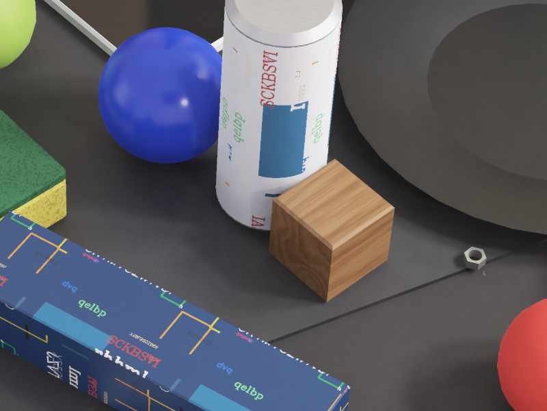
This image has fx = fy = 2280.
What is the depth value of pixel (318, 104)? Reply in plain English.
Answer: Measured from the camera, pixel (318, 104) is 104.8 cm away.
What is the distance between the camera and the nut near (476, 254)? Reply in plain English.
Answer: Seen from the camera, the nut near (476, 254) lies at a depth of 110.4 cm.
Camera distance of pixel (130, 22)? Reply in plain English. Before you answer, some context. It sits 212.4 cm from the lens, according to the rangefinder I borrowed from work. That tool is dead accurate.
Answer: The depth of pixel (130, 22) is 212.4 cm.
